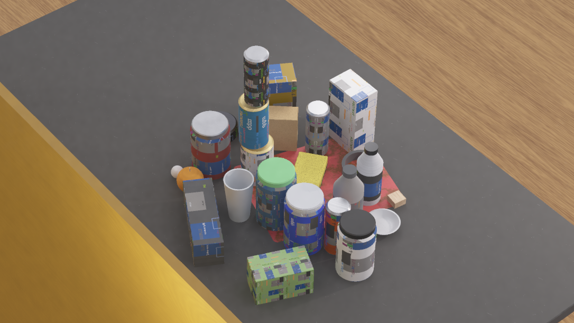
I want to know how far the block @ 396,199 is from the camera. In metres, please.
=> About 3.24m from the camera.
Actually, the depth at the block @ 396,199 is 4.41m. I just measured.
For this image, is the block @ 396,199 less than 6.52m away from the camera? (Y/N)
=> Y
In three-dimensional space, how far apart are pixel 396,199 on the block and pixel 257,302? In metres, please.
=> 0.57m
